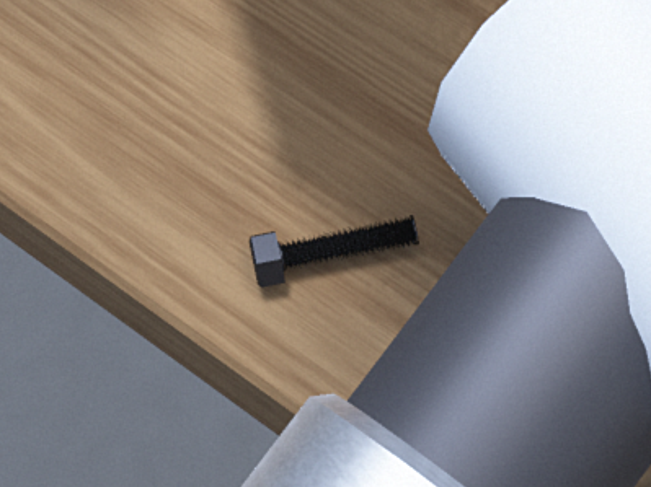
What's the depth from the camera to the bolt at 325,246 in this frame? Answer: 60.5 centimetres
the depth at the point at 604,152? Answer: 42.2 centimetres
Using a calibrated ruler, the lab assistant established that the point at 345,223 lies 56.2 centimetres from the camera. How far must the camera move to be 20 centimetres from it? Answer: 36.2 centimetres
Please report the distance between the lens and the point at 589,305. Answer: 38.3 centimetres
